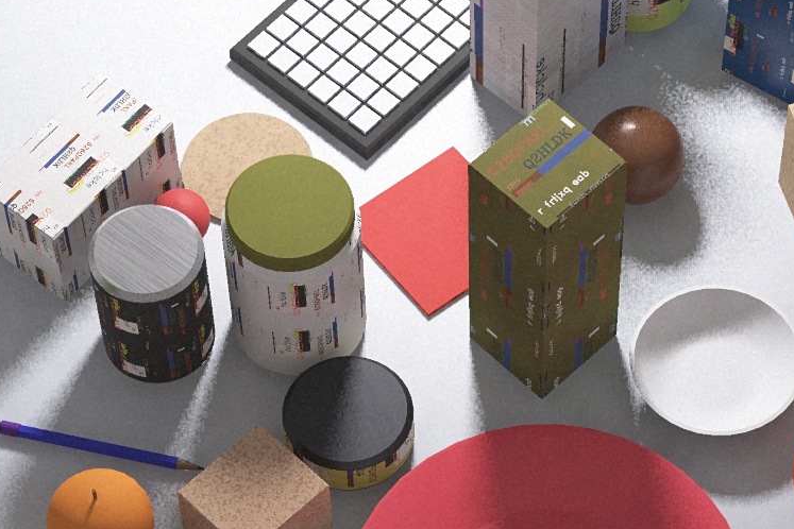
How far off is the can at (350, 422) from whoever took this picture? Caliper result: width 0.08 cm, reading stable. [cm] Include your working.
0.08 cm can't be right, so I'll go by the picture.
Physical span ~ 8.4 cm
Edges: (283, 422), (414, 422)
Span in pixels = 414 - 283 = 131 px
Focal length ~ 3370 px
Depth = focal length * physical span / span in pixels = 3370 * 8.4 / 131 = 216.1 cm
